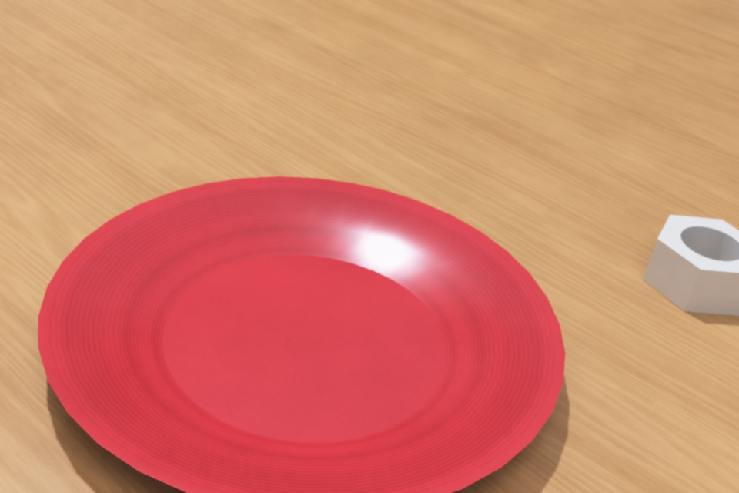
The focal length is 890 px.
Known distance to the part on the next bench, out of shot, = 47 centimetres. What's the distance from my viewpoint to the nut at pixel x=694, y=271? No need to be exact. ~34 centimetres
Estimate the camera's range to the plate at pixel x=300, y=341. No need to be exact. ~30 centimetres
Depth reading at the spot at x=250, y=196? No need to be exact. ~35 centimetres
